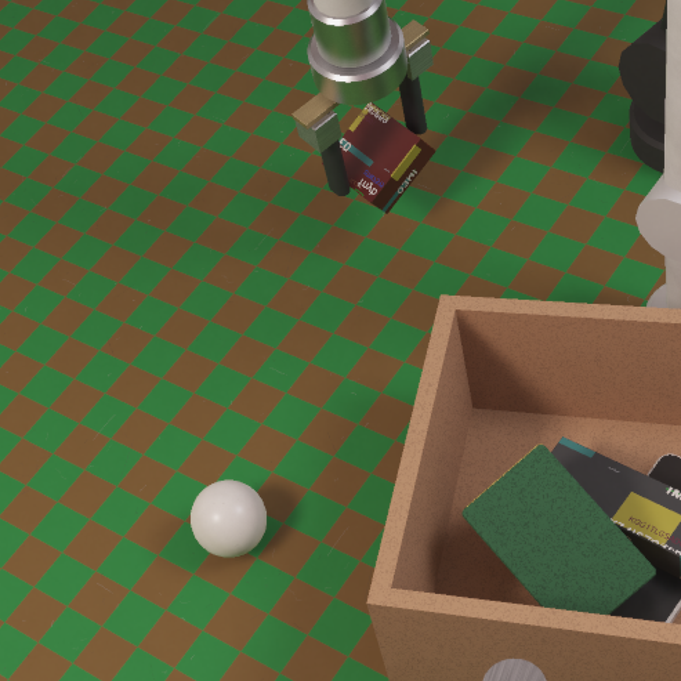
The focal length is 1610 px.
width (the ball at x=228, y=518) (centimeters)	5.5
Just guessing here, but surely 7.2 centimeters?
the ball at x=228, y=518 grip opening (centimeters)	5.5
